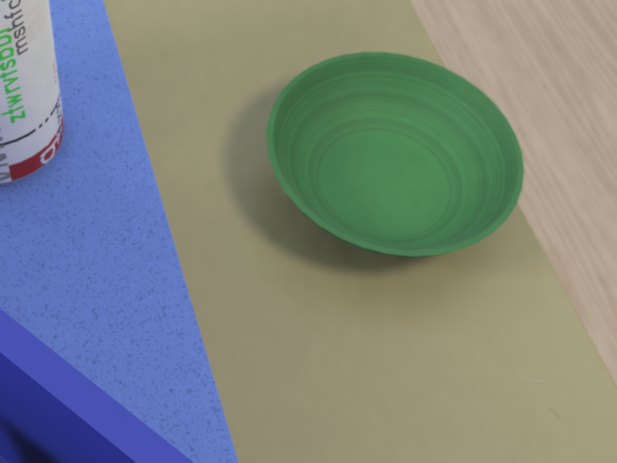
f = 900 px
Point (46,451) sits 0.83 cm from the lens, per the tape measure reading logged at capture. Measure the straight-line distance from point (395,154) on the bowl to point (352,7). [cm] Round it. 11 cm
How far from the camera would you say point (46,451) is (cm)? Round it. 0.83 cm can't be right. It looks like about 29 cm.
